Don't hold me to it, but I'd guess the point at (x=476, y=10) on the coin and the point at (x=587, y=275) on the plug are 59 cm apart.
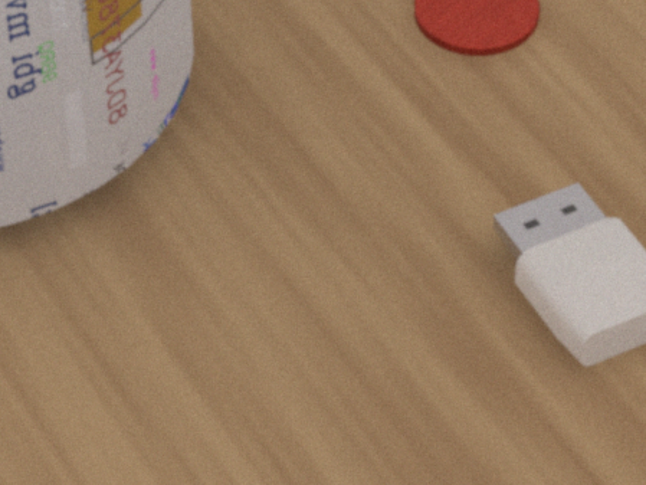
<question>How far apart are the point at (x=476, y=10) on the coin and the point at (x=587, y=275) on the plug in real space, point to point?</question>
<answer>about 6.2 cm</answer>
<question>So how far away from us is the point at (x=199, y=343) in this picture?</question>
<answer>about 37 cm</answer>
